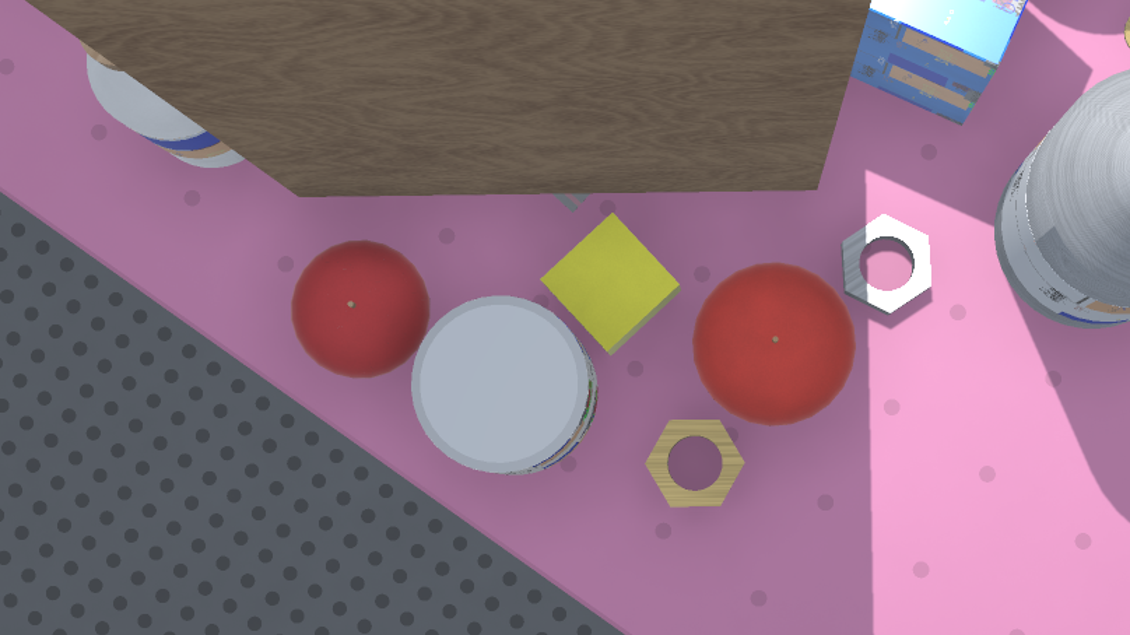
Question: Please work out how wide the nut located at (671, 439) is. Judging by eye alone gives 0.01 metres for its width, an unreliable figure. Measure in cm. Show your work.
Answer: Distance from the camera ≈ 141.7 cm
Edges: (646, 462), (744, 462)
Size in the image = 744 - 646 = 98 px
Focal length ≈ 3190 px
Real size = distance from the camera * size in the image / focal length = 141.7 * 98 / 3190 = 4.4 cm
